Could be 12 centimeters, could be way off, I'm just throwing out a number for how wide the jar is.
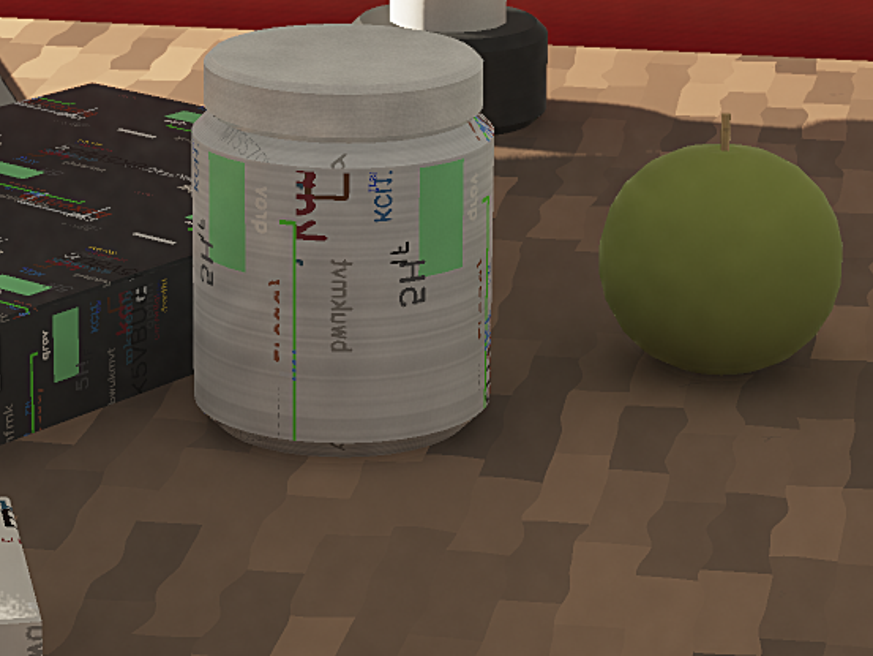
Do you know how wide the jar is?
Around 7.6 centimeters across.
